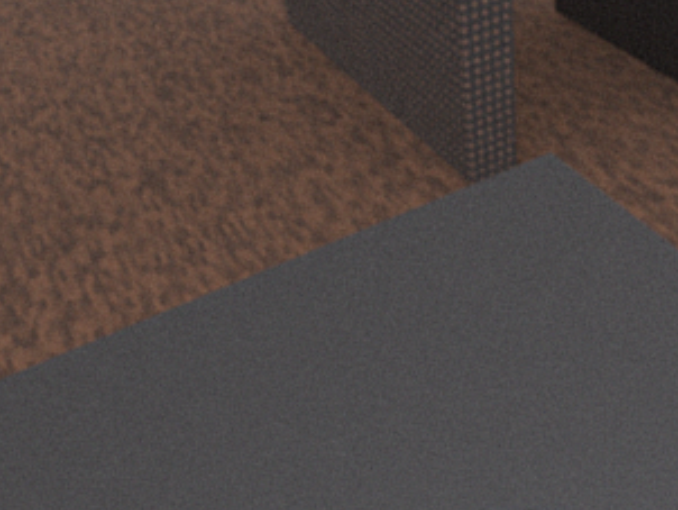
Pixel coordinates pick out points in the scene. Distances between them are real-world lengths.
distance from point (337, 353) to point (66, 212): 1.539 metres.
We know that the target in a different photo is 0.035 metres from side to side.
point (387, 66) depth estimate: 1.9 metres.
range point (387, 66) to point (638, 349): 1.572 metres.
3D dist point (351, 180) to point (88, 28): 1.026 metres.
